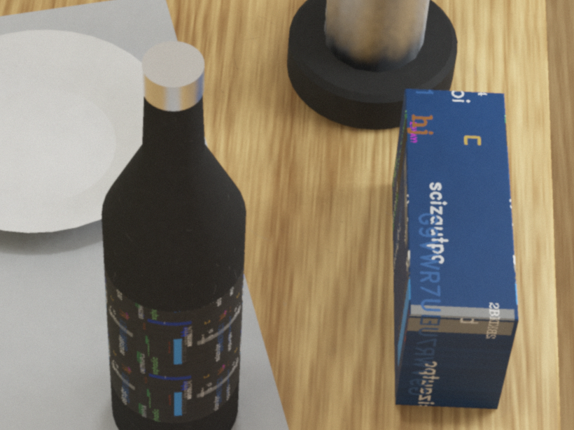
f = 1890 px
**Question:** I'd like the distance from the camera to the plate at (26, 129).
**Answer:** 126.1 cm

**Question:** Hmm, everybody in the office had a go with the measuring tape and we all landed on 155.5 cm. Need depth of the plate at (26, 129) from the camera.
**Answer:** 155.5 cm

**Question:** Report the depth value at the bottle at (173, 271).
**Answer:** 119.4 cm

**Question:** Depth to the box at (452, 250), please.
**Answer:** 135.7 cm

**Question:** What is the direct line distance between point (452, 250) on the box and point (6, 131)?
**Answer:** 41.2 cm

